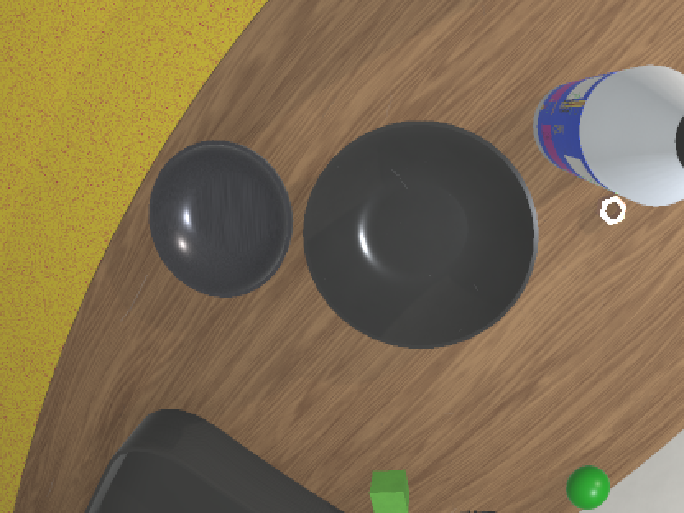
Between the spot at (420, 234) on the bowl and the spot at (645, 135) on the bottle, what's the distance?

20.2 cm

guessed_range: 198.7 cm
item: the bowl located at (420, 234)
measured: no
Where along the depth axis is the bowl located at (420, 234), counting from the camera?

35.1 cm

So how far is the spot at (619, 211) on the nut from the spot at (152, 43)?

126.4 cm

